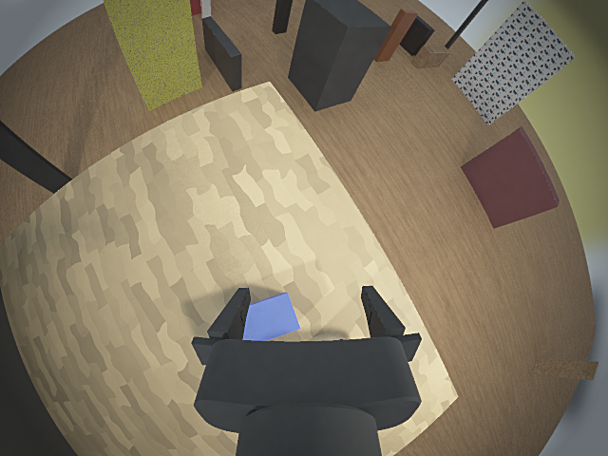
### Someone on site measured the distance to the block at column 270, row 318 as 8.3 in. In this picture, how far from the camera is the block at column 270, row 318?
8.3 in.

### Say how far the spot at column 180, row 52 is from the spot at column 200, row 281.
41.1 in.

